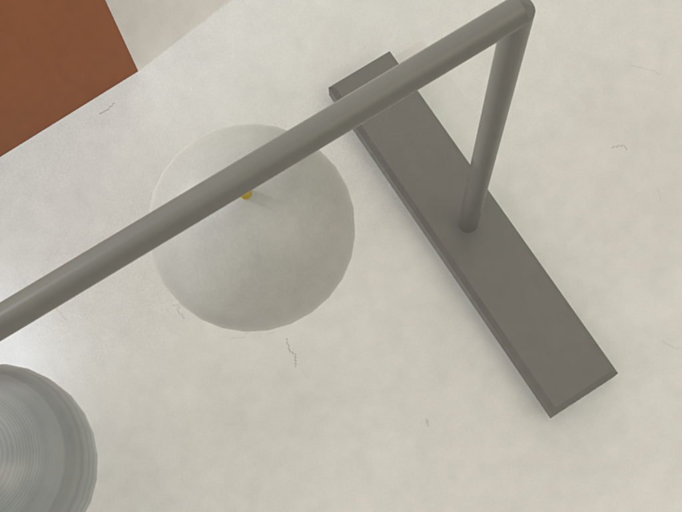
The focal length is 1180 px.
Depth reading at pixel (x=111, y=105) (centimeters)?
49.6cm

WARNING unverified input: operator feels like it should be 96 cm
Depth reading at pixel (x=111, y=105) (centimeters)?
49.6cm

